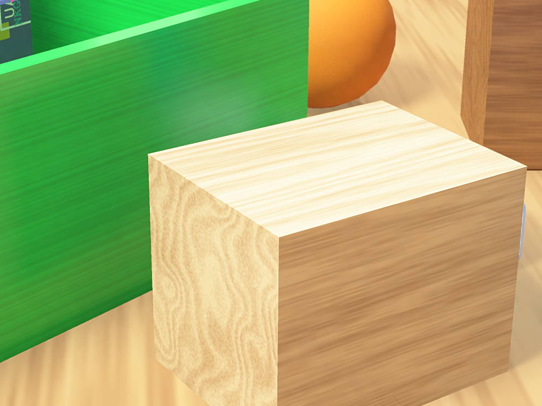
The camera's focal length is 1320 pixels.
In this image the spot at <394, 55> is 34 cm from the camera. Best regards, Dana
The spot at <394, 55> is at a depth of 34 cm.
